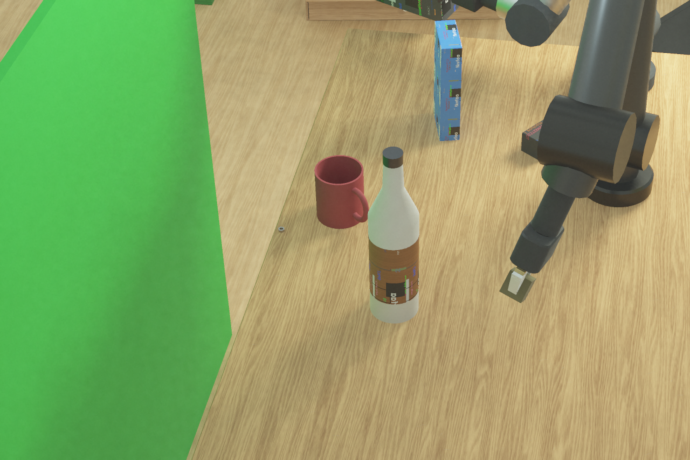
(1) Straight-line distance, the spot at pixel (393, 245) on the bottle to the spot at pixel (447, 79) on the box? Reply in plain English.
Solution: Somewhere around 0.48 m.
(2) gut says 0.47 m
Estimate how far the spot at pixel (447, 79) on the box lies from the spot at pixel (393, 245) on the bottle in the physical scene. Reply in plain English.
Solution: Approximately 0.48 m.
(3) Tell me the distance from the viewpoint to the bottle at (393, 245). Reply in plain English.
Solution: The bottle at (393, 245) sits about 2.05 m away.
